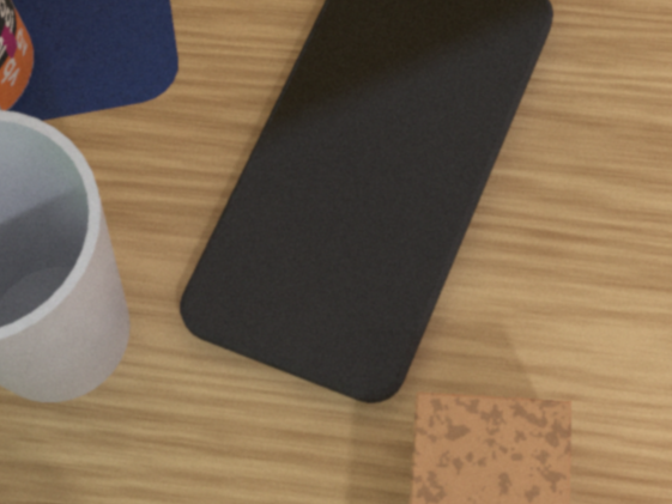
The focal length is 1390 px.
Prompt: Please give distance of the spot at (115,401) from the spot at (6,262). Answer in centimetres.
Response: 5.6 cm.

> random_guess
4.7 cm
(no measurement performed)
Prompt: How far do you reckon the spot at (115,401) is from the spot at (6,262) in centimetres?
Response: 5.6 cm.

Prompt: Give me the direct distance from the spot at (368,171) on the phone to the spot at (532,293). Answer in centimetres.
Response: 6.6 cm.

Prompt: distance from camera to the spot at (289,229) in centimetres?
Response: 44.7 cm.

